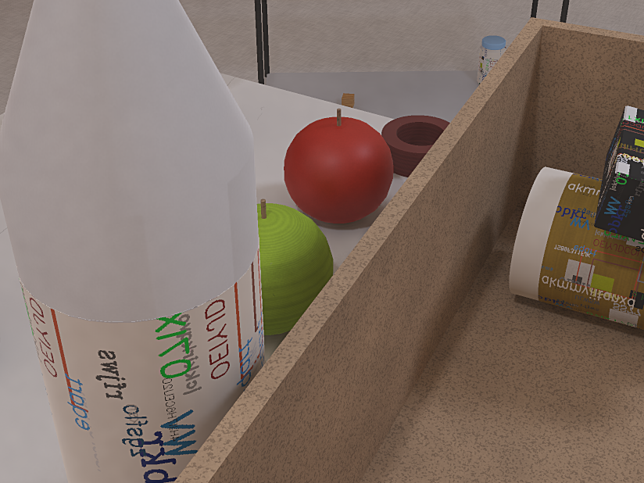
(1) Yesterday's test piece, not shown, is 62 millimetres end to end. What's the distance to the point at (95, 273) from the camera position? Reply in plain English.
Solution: The point at (95, 273) is at a depth of 258 millimetres.
